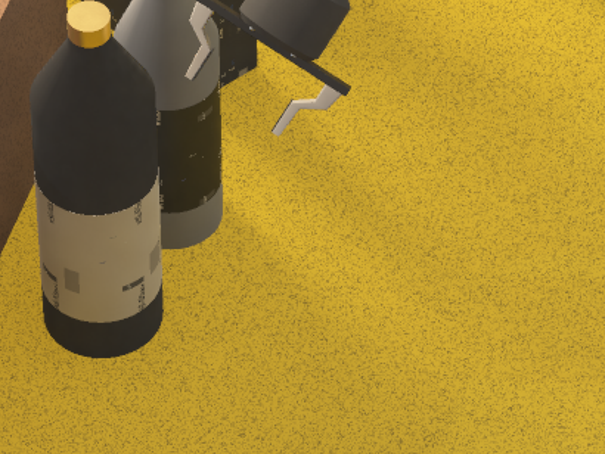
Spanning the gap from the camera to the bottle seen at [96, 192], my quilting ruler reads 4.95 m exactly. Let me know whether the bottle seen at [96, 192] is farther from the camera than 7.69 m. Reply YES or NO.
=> NO
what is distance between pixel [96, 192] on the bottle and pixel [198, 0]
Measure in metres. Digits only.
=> 0.21
